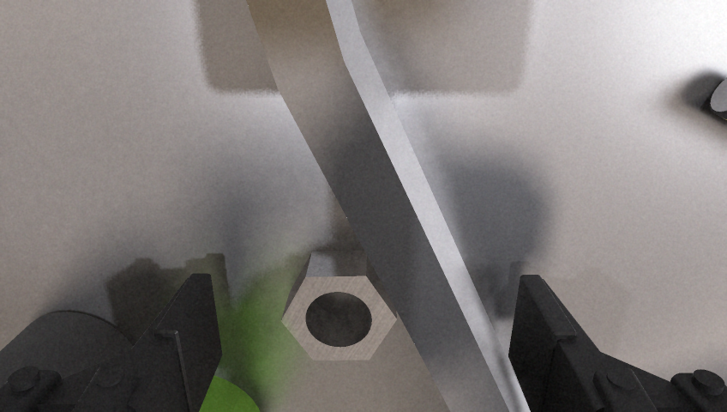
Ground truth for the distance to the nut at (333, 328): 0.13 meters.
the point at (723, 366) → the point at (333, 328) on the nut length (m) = 0.113
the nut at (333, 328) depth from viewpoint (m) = 0.13
